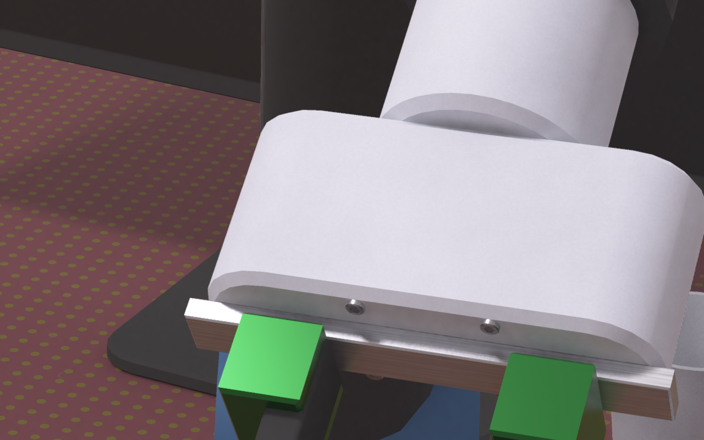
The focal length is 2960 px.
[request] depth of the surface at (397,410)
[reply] Roughly 117.6 centimetres.
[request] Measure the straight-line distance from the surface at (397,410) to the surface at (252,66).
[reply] Roughly 36.7 centimetres.
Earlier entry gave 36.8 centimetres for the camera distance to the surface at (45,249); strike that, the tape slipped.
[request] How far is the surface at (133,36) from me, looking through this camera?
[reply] Roughly 152.7 centimetres.
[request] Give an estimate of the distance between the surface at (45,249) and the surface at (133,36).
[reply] Roughly 16.9 centimetres.
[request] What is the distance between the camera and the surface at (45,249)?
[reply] Roughly 164 centimetres.
